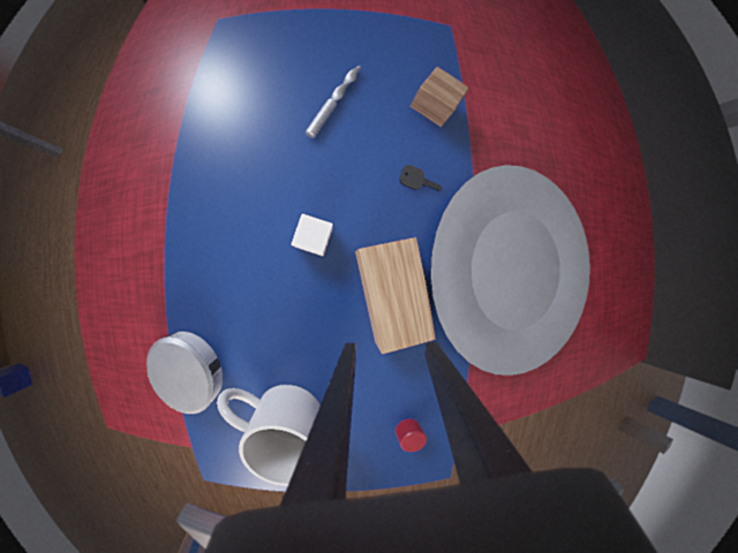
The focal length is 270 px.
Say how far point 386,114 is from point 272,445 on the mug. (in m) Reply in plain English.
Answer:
My estimate is 0.377 metres.
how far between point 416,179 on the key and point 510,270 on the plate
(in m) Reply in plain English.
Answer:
I get 0.148 metres.
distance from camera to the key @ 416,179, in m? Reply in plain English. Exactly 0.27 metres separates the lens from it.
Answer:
It's 0.27 metres away.
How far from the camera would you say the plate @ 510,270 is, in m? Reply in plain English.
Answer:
It's 0.289 metres away.
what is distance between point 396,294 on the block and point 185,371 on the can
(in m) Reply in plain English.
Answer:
I get 0.22 metres.
